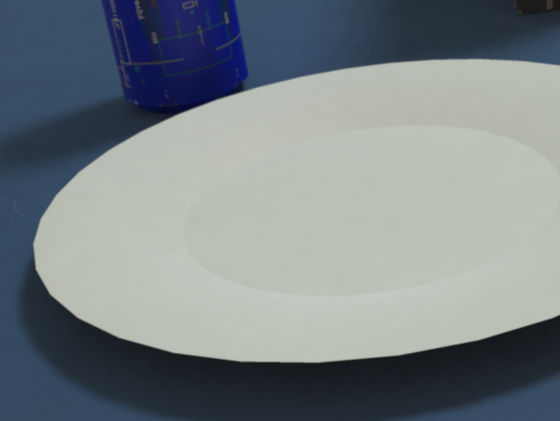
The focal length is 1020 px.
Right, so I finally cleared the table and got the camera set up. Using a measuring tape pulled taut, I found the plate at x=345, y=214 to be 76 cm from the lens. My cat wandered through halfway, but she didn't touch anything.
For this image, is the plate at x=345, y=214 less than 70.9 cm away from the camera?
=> Nope
